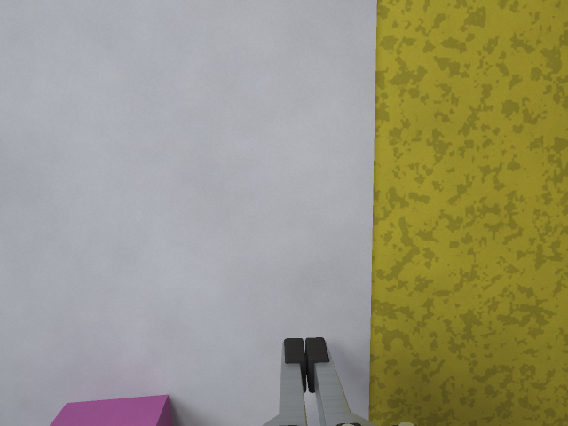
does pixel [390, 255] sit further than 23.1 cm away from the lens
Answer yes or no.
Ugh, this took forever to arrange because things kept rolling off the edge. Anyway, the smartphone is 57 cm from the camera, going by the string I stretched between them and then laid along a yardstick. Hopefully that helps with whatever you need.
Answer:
No.
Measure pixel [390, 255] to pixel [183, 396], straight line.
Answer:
Around 11.6 cm.
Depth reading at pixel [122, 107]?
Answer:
Around 15.7 cm.
